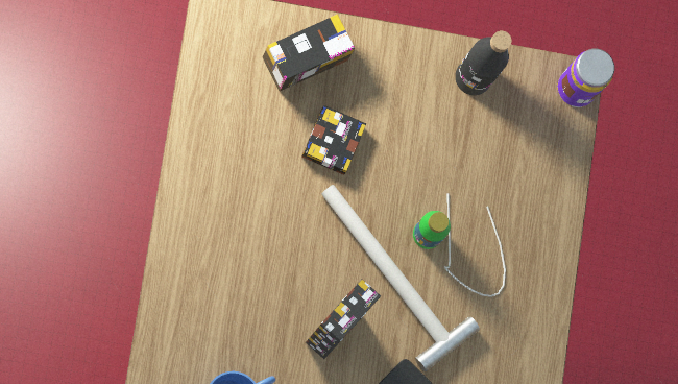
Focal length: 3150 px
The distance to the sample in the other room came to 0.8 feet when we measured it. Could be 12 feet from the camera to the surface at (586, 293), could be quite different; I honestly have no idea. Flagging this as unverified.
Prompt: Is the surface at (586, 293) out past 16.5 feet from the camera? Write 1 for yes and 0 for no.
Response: 1

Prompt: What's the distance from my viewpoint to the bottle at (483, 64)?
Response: 16 feet

